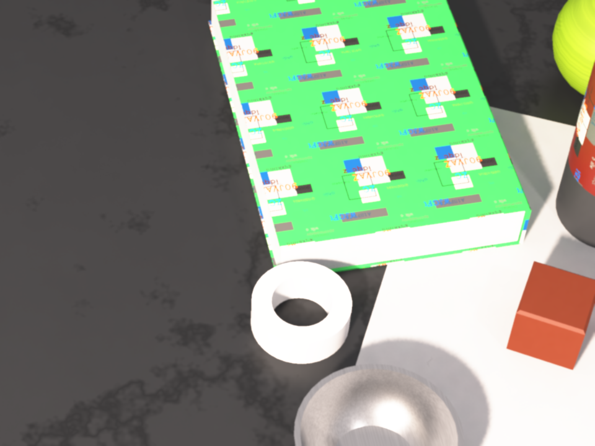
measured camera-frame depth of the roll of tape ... 81 centimetres
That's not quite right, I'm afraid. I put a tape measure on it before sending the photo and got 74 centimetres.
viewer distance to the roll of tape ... 74 centimetres
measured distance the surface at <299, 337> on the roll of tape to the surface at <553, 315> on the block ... 12 centimetres
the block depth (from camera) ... 73 centimetres
